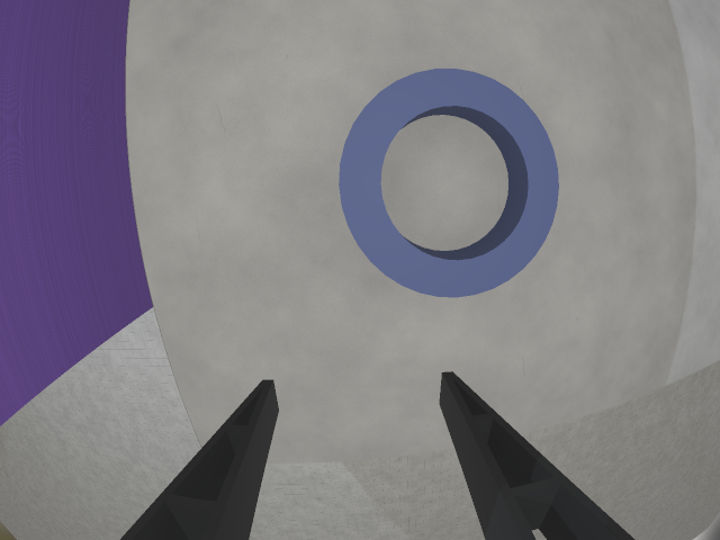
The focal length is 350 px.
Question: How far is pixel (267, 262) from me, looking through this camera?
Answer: 191 millimeters

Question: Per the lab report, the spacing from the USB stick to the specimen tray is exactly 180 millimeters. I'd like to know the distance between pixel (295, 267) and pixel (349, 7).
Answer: 152 millimeters

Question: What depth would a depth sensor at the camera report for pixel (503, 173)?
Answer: 182 millimeters

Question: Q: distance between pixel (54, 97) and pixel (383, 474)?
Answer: 1549 millimeters

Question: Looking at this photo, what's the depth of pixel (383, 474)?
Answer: 1262 millimeters

